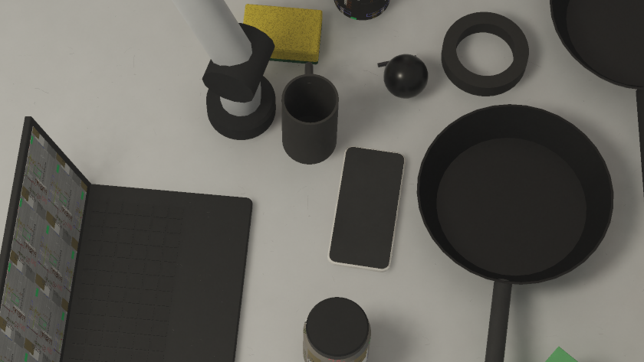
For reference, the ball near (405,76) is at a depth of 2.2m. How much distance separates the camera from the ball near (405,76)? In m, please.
2.2m
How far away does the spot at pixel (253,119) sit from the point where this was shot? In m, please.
Roughly 2.19m
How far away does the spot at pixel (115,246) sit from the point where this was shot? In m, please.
Roughly 2.15m
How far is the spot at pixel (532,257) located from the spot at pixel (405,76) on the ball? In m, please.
Roughly 0.27m
